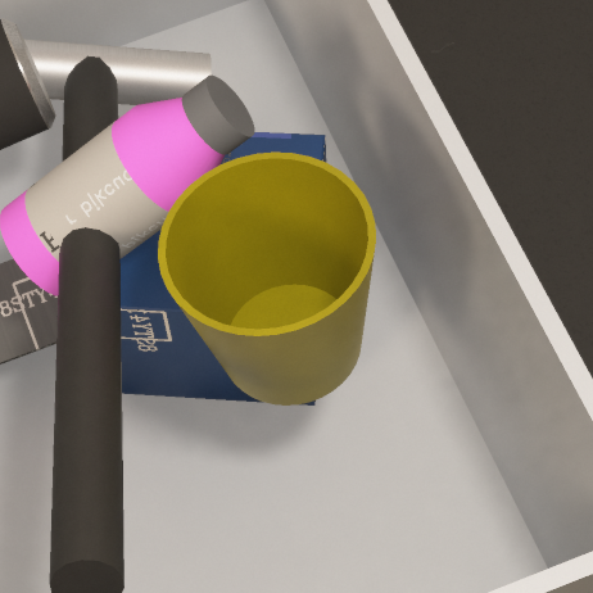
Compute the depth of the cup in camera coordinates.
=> roughly 75.8 centimetres
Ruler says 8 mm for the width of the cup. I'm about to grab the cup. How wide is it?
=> It looks closer to 8 centimetres, so I'd double-check that 8 mm.
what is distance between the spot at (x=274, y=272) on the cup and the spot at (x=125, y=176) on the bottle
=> roughly 7.6 centimetres
